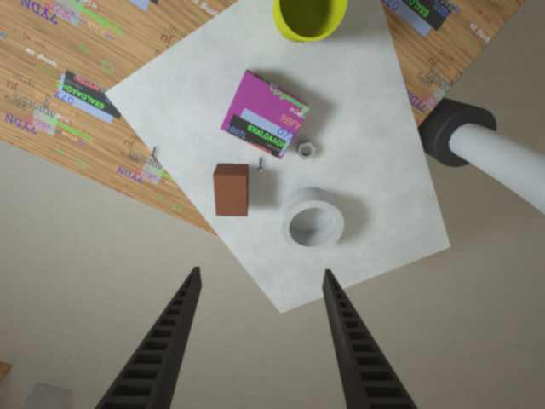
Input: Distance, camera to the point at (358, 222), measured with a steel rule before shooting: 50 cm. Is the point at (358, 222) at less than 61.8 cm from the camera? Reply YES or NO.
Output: YES.
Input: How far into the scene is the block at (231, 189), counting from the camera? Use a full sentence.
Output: The block at (231, 189) has a depth from the camera of 40.6 cm.
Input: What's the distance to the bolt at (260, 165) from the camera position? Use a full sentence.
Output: Seen from the camera, the bolt at (260, 165) lies at a depth of 43.4 cm.
